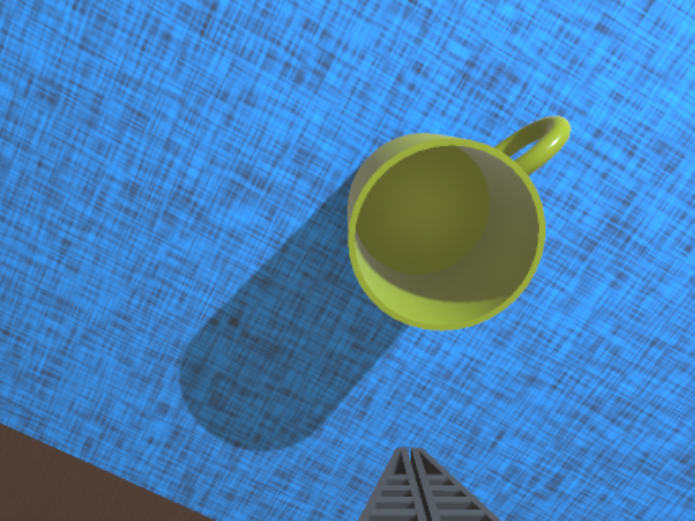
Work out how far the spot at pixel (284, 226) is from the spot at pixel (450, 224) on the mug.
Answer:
4.1 in
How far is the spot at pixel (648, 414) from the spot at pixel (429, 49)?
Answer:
11.2 in
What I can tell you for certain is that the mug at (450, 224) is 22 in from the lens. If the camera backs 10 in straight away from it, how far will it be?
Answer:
32 in
